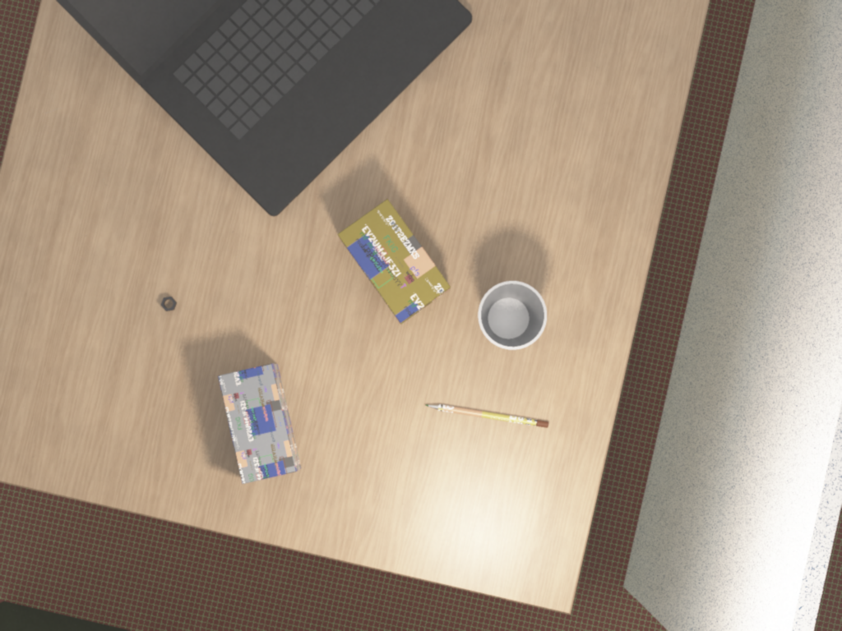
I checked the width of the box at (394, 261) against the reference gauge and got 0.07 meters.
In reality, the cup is 0.08 meters wide.
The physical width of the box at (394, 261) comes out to 0.07 meters.
